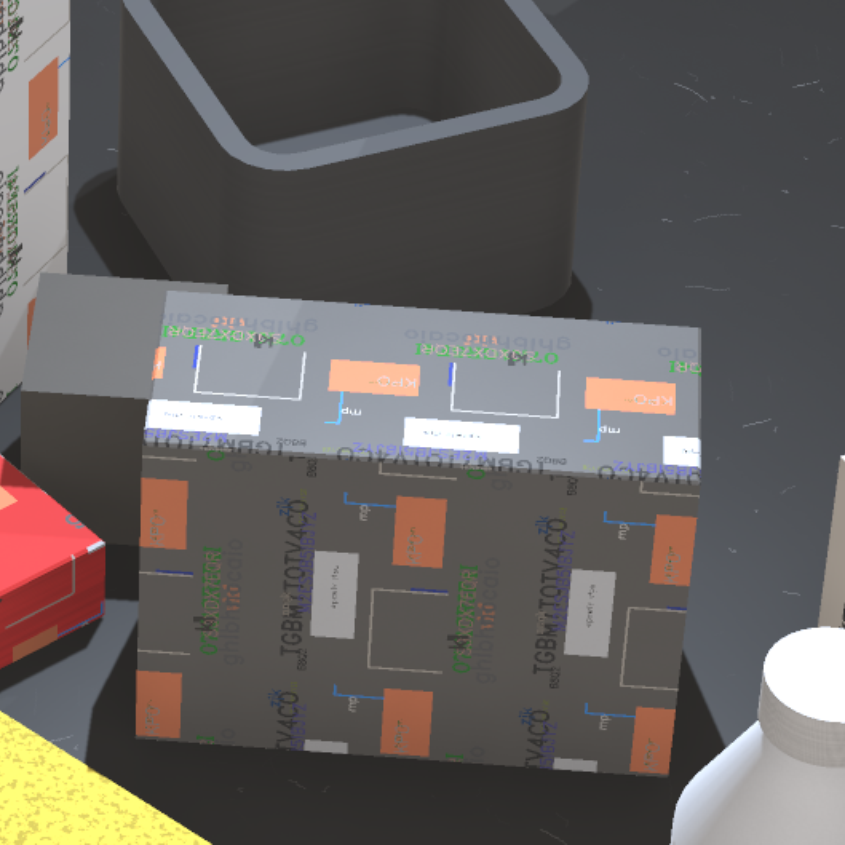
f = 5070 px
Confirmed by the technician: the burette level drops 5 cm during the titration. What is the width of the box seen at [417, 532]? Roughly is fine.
approx. 13 cm
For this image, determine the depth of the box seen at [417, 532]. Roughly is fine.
approx. 123 cm
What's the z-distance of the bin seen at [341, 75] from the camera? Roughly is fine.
approx. 148 cm
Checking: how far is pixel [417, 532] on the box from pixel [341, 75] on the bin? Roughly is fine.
approx. 28 cm
